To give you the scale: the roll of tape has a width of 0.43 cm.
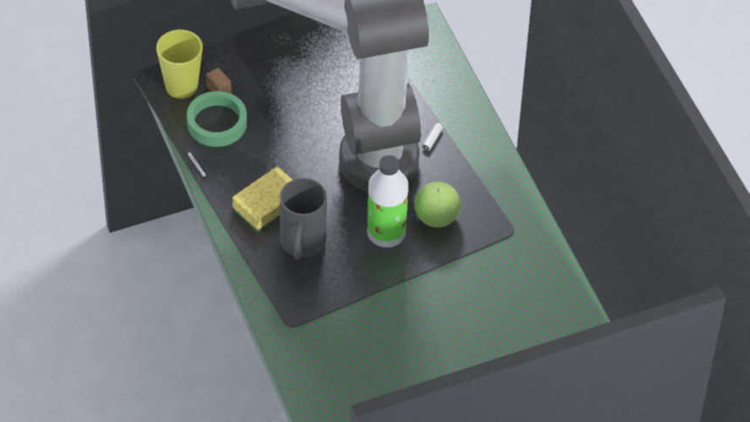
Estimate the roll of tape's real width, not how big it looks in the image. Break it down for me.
0.43 cm can't be right, so I'll go by the picture.
Distance ~ 433.8 cm
Edge pixels: (187, 119), (246, 119)
Size in the image = 246 - 187 = 59 px
Focal length ~ 2680 px
Physical size = distance * size in the image / focal length = 433.8 * 59 / 2680 = 9.6 cm
